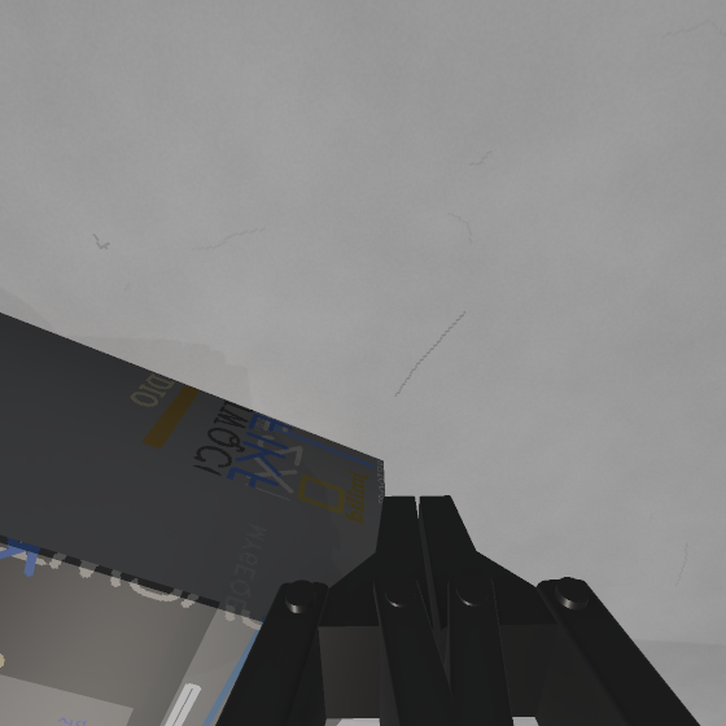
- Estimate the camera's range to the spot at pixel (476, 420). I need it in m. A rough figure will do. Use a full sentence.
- The camera sees the spot at pixel (476, 420) at a depth of 0.14 meters.
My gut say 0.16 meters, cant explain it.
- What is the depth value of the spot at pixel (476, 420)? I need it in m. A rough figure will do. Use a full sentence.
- The z-distance from the camera to the spot at pixel (476, 420) is 0.14 meters.
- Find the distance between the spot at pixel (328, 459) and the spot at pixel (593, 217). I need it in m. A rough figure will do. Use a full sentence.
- The Euclidean distance from the spot at pixel (328, 459) to the spot at pixel (593, 217) measures 0.1 meters.
